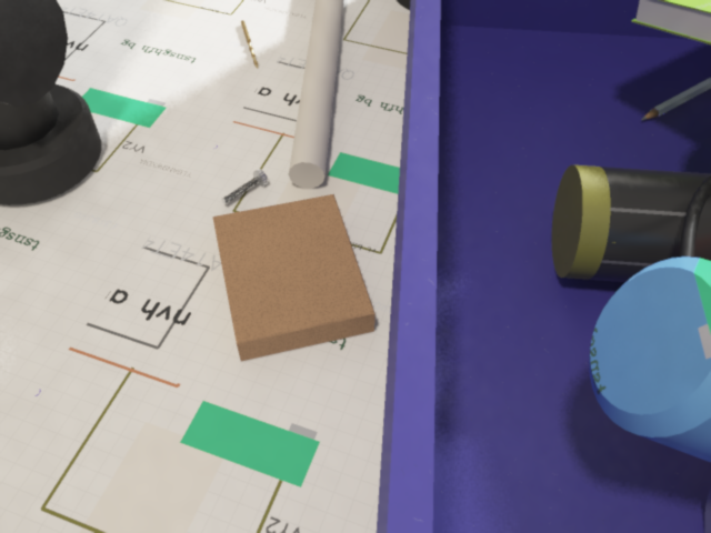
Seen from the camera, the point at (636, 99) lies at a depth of 52.9 cm.
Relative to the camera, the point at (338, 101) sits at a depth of 52.9 cm.
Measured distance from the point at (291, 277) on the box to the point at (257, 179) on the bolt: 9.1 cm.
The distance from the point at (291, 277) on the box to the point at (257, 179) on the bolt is 9.1 cm.
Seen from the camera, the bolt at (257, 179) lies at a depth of 42.6 cm.
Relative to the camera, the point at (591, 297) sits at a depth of 37.8 cm.
